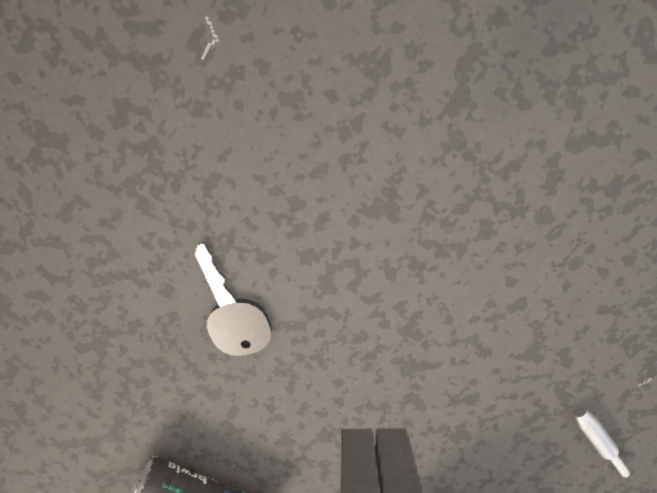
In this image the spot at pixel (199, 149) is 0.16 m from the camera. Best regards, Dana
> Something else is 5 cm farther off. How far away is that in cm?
Going by the figure you gave, it's 21 cm.
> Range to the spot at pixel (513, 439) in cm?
21.5 cm from the camera.
